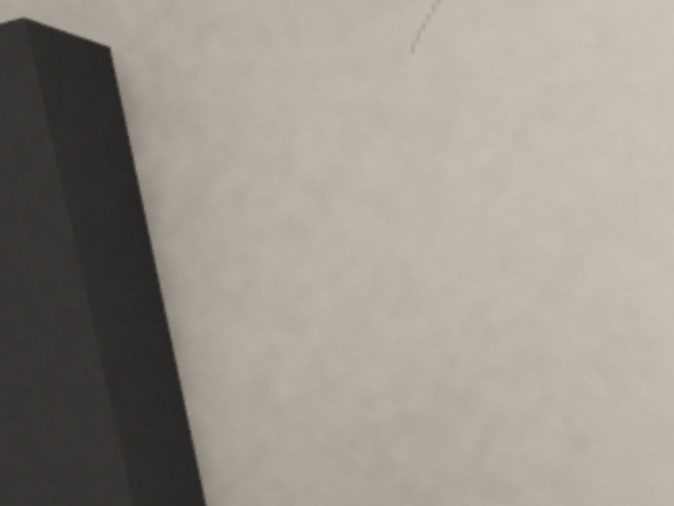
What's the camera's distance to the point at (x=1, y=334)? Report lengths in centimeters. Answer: 12
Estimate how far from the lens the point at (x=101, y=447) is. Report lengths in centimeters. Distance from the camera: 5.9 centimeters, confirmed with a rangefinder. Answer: 5.9
